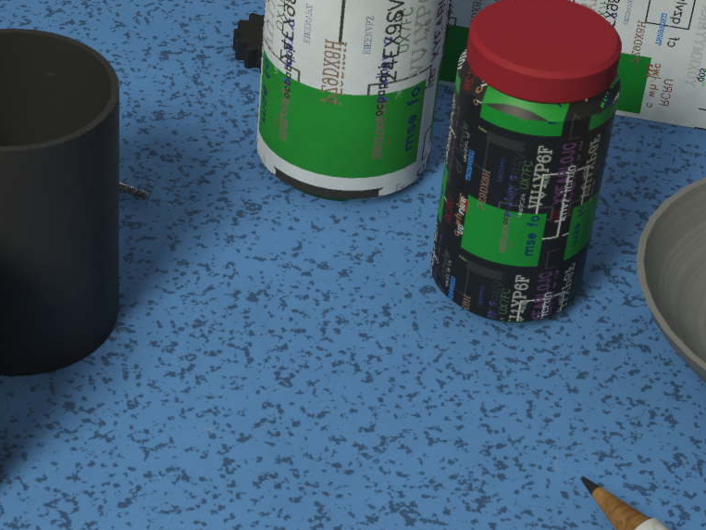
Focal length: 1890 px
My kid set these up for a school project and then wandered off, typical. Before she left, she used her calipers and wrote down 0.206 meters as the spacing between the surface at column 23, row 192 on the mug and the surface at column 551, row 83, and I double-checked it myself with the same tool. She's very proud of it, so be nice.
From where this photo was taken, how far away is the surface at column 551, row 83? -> 0.731 meters
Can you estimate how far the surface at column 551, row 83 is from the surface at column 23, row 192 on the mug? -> 0.206 meters
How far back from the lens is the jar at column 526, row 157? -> 0.75 meters
